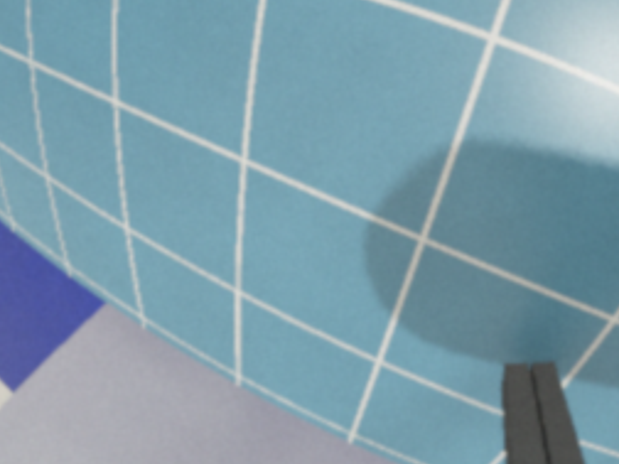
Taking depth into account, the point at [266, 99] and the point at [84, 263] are 6.4 inches apart.
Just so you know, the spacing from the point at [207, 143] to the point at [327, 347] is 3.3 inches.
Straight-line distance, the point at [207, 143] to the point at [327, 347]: 3.3 inches.
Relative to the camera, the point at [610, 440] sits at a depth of 5.6 inches.
